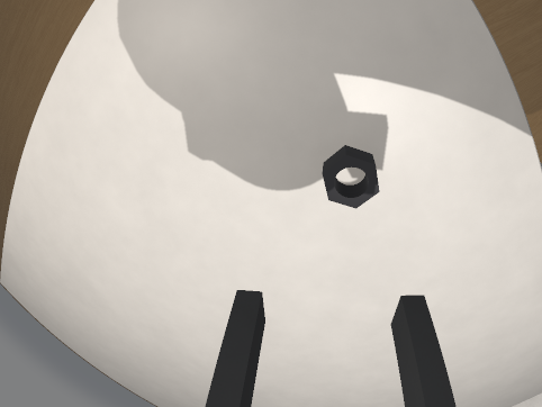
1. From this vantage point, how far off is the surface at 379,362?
36.1 centimeters
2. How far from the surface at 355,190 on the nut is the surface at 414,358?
14.8 centimeters
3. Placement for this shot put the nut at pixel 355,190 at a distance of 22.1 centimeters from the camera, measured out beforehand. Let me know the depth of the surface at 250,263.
29.6 centimeters
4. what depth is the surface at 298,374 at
41 centimeters
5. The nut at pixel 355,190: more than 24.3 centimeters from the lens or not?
no
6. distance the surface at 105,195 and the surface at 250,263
17.2 centimeters
